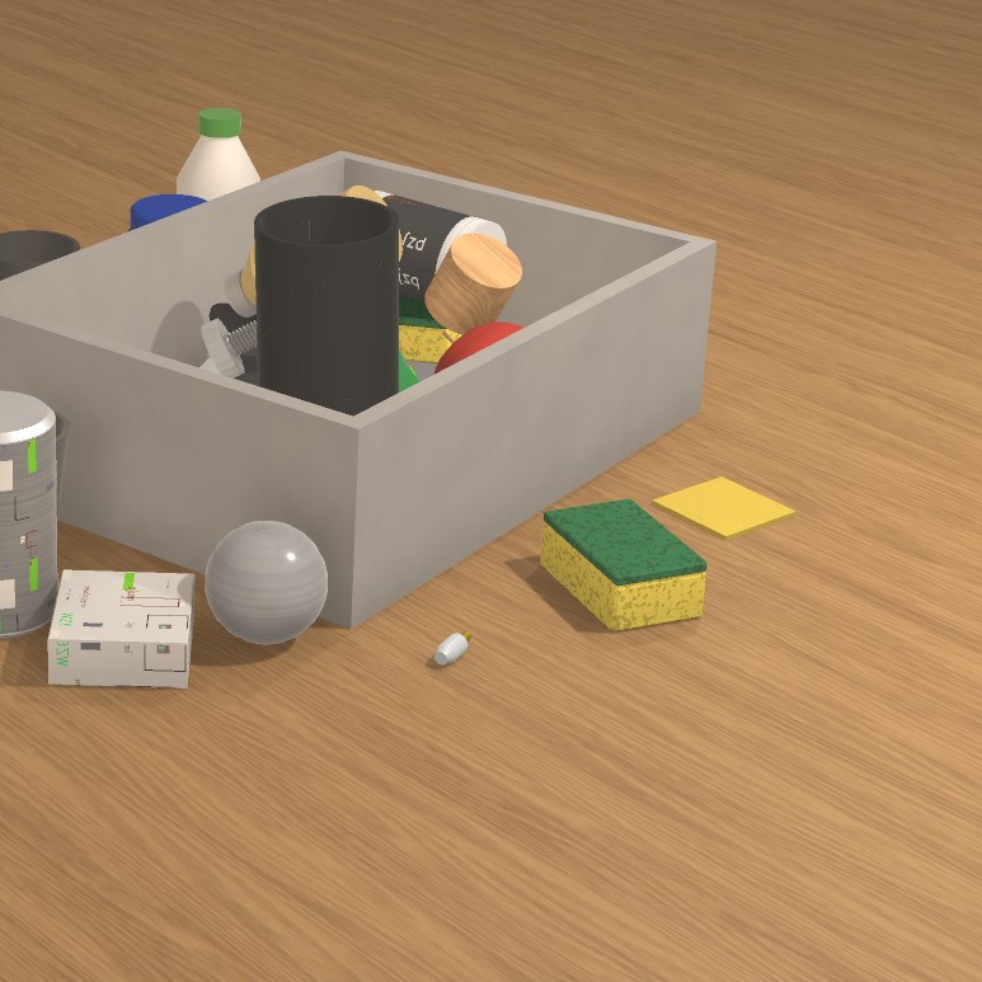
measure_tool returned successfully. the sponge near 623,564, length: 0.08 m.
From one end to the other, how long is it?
0.08 m
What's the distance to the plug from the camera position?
1.07 m
